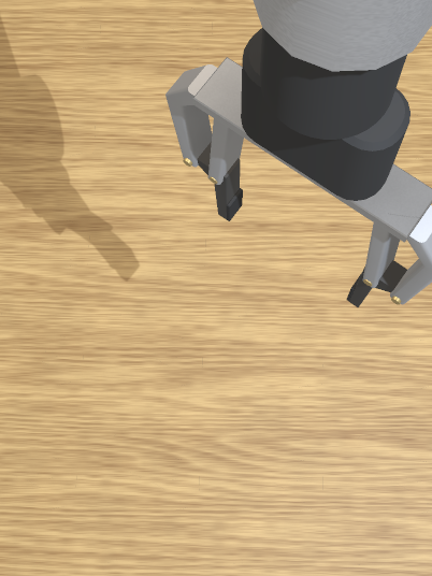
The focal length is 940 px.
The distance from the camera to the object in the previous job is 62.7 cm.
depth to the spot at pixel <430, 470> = 134 cm
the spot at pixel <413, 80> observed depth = 145.8 cm
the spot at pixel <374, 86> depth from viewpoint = 27.4 cm
